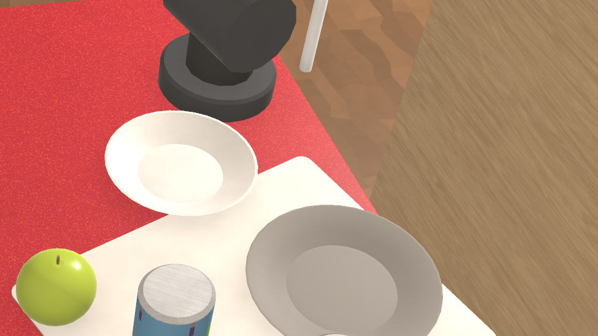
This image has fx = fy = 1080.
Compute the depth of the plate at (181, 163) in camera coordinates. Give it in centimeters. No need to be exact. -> roughly 120 centimetres
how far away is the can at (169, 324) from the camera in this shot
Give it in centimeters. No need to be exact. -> roughly 90 centimetres
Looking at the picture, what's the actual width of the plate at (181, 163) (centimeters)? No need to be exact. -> roughly 16 centimetres
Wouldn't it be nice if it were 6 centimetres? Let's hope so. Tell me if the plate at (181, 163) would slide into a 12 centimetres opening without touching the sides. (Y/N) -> N
